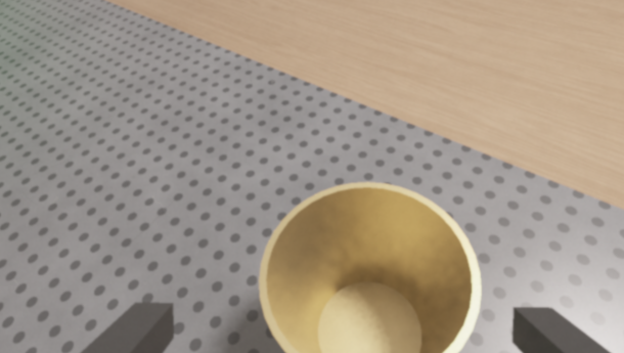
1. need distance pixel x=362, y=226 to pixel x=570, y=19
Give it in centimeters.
198.4
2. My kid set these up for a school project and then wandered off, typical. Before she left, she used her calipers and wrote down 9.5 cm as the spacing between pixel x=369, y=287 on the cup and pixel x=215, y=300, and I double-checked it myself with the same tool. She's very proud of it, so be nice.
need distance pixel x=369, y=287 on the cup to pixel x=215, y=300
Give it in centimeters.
9.5
